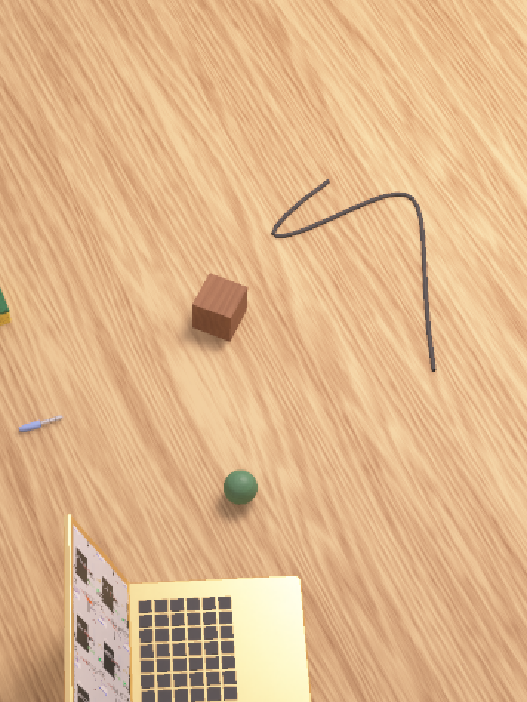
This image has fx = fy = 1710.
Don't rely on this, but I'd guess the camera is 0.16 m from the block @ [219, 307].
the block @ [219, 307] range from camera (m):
2.23
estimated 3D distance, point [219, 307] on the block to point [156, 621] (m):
0.43
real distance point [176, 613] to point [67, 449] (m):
0.27
